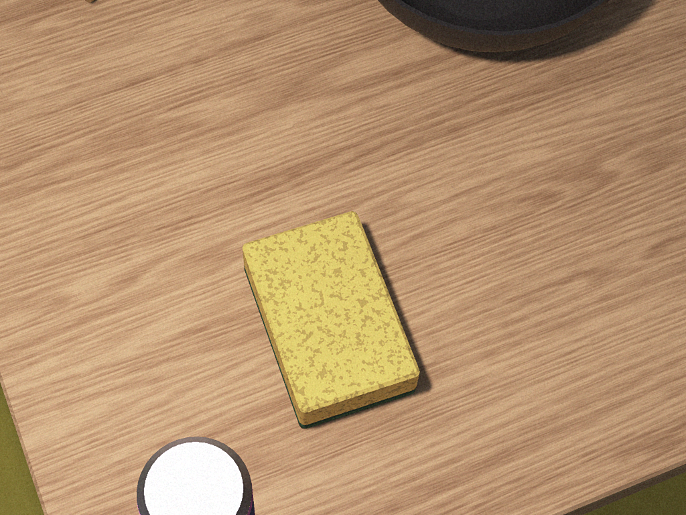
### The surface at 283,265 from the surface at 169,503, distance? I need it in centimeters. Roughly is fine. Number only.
20

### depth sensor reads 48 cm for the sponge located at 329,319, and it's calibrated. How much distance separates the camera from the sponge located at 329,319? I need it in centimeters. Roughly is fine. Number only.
48

